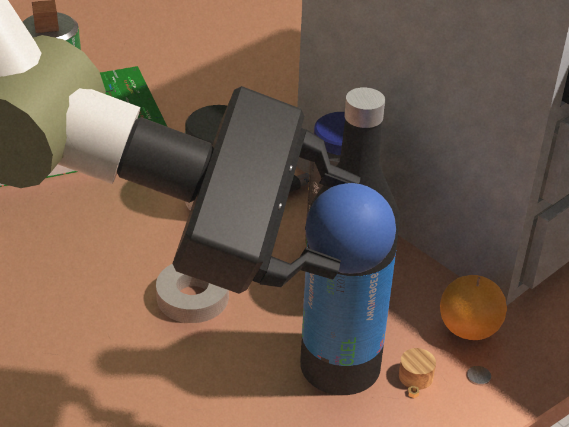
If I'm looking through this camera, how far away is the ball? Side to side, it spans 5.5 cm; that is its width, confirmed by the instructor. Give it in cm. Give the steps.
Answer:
Actual size = 5.5 cm (given)
Edges: (317, 198), (386, 254)
Size in pixels = sqrt((386 - 317)^2 + (254 - 198)^2) = 89 px
Focal length: about 1090 px
Distance = focal length * actual size / size in pixels = 1090 * 5.5 / 89 = 67.4 cm
